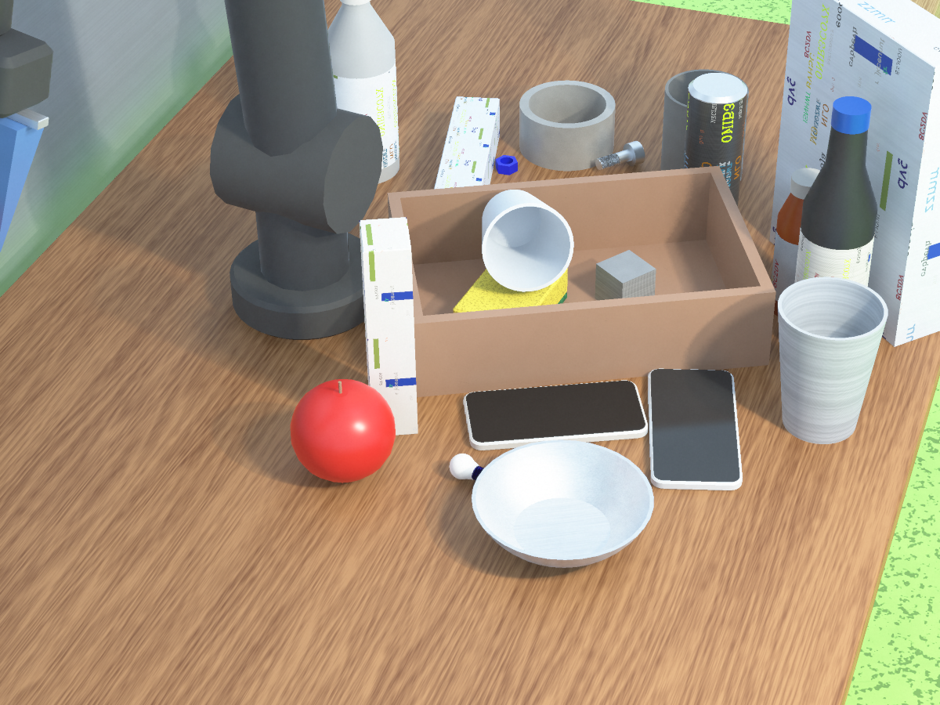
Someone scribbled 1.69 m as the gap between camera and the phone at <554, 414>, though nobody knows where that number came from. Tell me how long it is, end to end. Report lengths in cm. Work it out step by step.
Distance from the camera ~ 159.3 cm
Opposite edges: (466, 422), (642, 408)
Span in the image = sqrt((642 - 466)**2 + (422 - 408)**2) = 177 px
Focal length ~ 1970 px
True span = distance from the camera * span in the image / focal length = 159.3 * 177 / 1970 = 14.3 cm
